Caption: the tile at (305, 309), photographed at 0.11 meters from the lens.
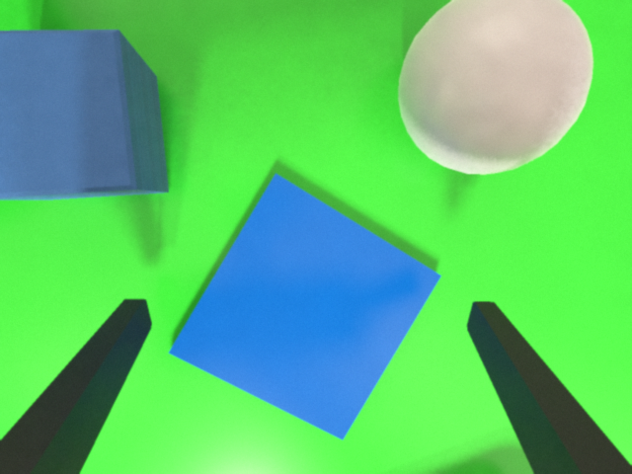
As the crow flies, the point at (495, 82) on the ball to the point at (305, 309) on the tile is 0.071 meters.
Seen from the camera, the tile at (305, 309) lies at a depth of 0.11 meters.
